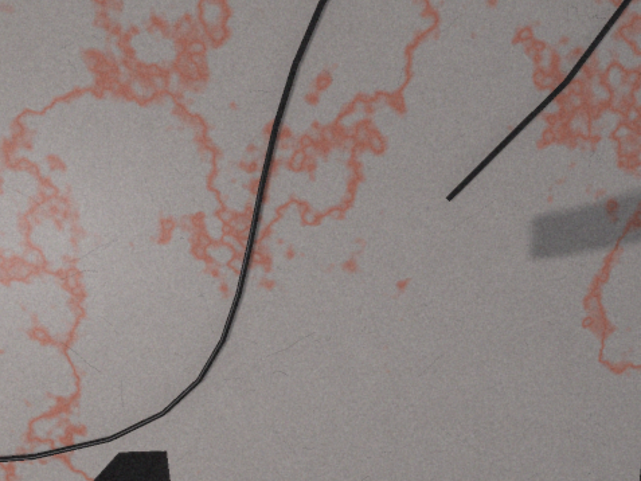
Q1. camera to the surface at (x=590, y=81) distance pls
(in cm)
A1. 23.1

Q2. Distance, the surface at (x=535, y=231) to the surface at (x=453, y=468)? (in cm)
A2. 14.6

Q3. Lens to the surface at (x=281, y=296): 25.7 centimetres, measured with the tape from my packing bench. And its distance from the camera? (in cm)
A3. 25.7

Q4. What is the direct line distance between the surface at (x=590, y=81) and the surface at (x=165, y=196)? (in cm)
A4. 22

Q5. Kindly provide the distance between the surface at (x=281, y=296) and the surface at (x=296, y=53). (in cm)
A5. 12.2

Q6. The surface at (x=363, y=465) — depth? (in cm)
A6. 27.4

